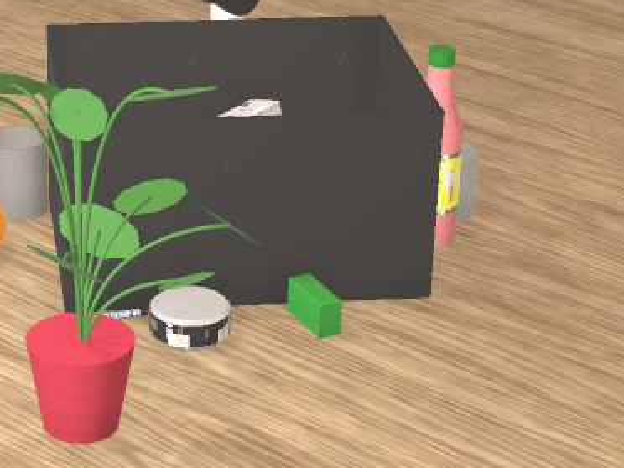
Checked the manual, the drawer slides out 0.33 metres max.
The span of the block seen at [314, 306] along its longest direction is 0.07 metres.
